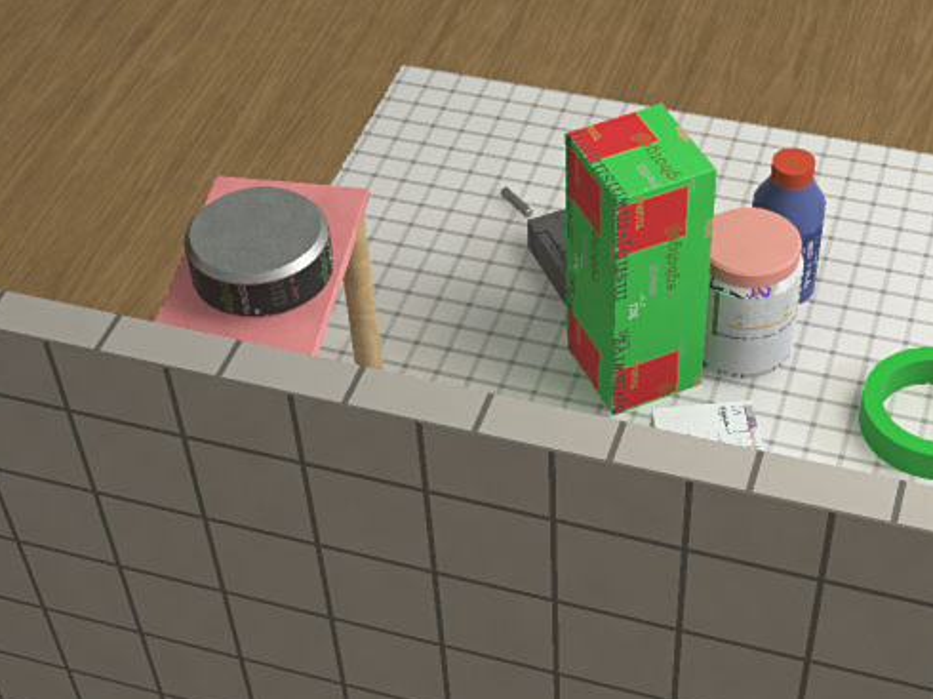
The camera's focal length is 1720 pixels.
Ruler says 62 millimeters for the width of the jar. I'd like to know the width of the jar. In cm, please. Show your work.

True size = 6.2 cm (given)
There's nothing to calculate: the width is 6.2 cm.
